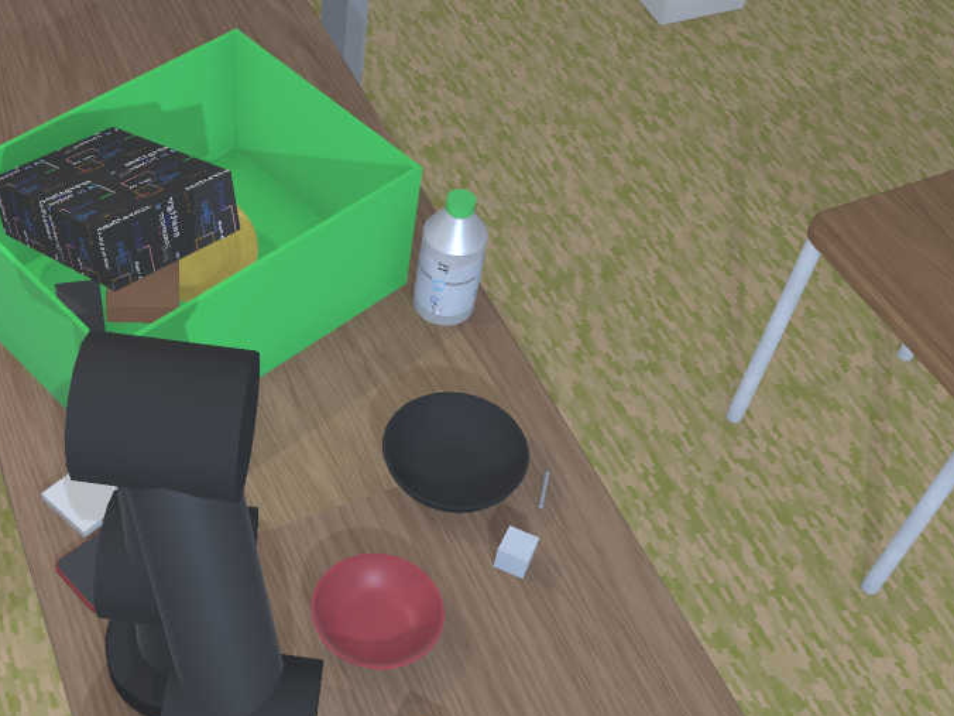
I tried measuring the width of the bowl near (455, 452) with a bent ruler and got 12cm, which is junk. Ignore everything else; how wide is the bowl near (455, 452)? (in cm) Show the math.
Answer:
Distance ≈ 134.9 cm
Edges: (383, 452), (528, 452)
Apparent span = 528 − 383 = 145 px
Focal length ≈ 1350 px
Physical span = distance × apparent span ÷ focal length = 134.9 × 145 ÷ 1350 = 14.5 cm
